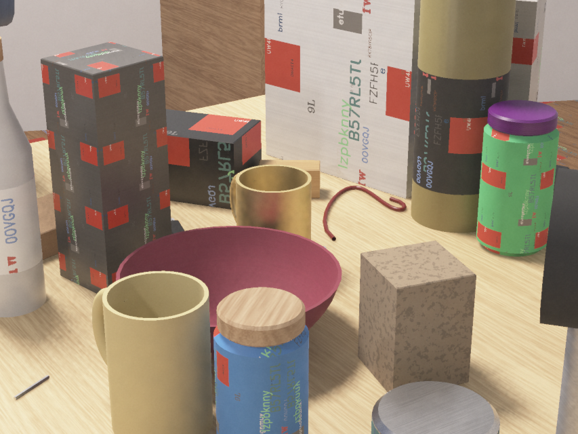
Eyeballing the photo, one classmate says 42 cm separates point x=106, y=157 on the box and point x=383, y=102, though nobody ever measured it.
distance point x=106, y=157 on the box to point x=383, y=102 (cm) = 34.7
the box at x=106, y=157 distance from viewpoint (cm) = 92.4
